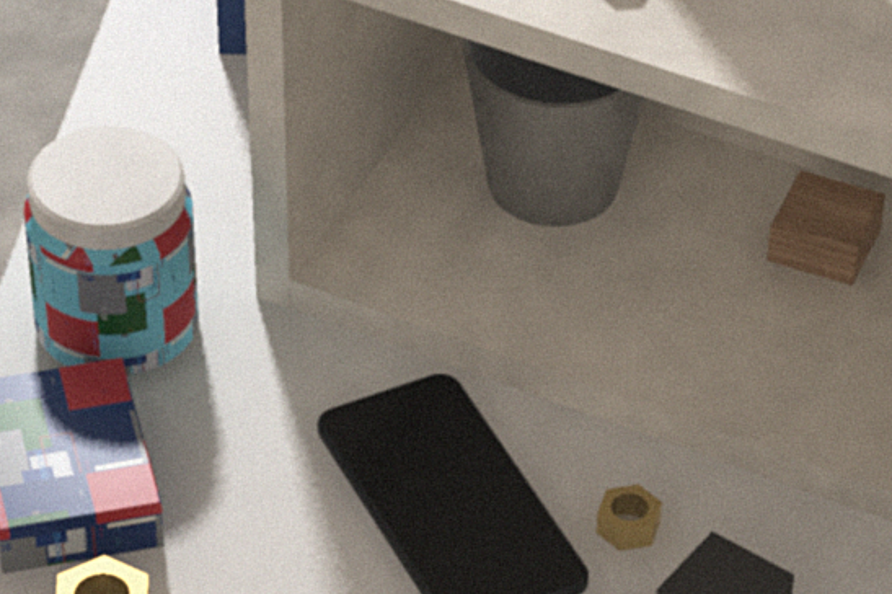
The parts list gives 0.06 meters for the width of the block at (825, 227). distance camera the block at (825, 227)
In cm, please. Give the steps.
Actual size ~ 6.0 cm (given)
Edge pixels: (779, 214), (874, 241)
Size in the image = sqrt((874 - 779)**2 + (241 - 214)**2) = 99 px
Focal length ~ 3780 px
Distance from the camera = focal length * actual size / size in the image = 3780 * 6.0 / 99 = 229.1 cm
